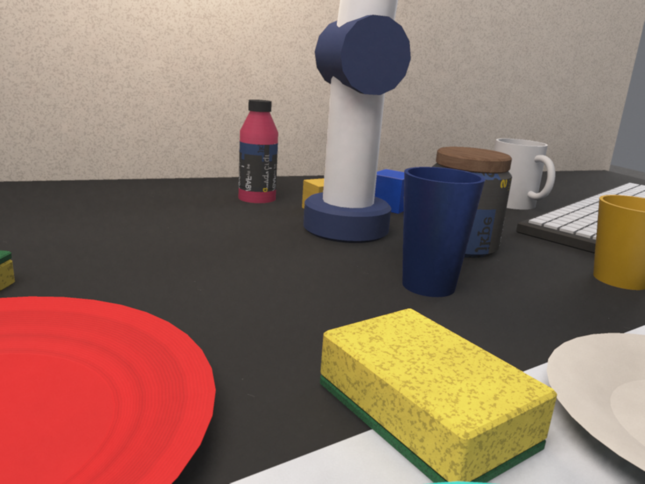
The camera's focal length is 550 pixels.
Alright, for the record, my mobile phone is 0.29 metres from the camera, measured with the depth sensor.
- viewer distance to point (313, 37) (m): 0.846
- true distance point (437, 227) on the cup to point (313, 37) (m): 0.514
